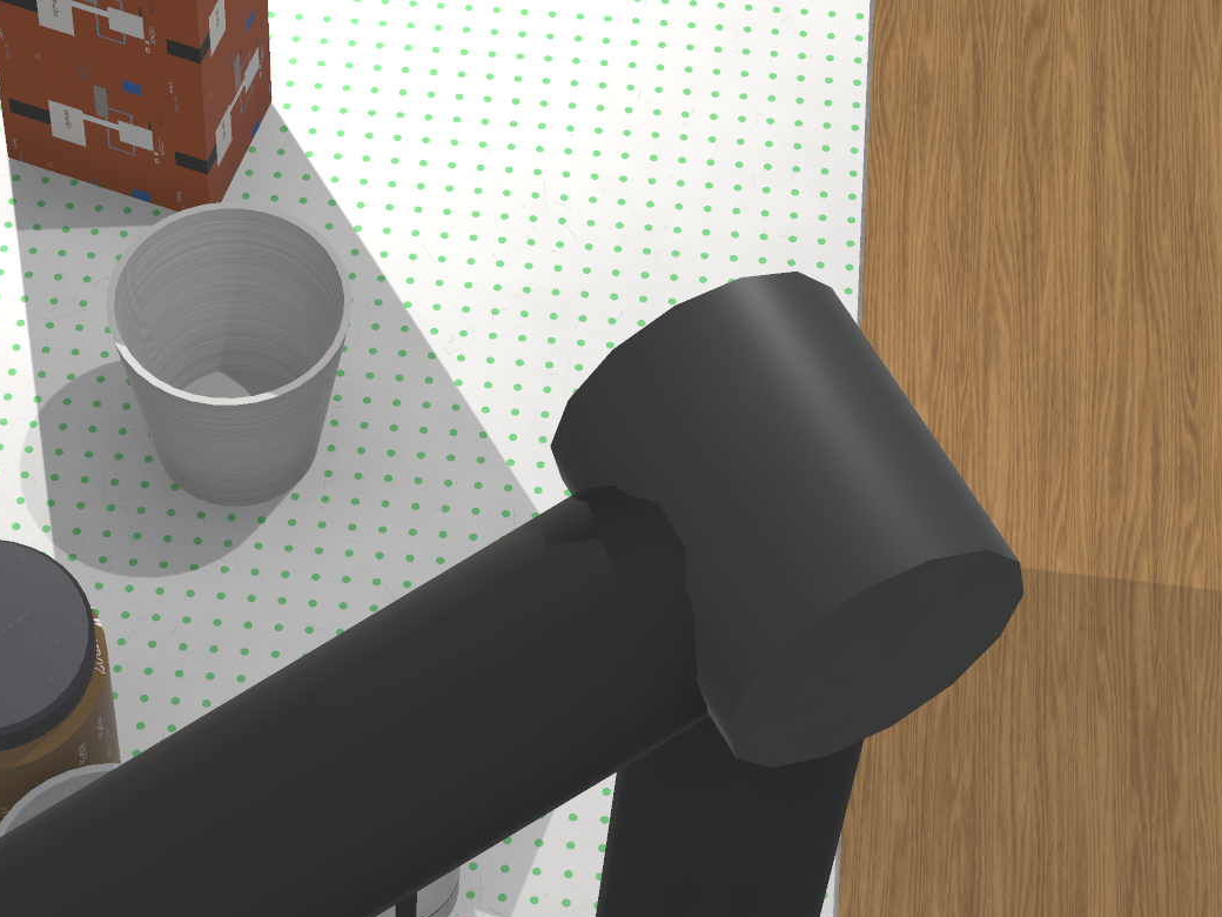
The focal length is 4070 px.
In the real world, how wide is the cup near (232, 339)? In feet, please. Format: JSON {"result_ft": 0.3}
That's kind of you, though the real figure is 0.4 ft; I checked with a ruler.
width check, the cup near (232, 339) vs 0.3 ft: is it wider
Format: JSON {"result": true}
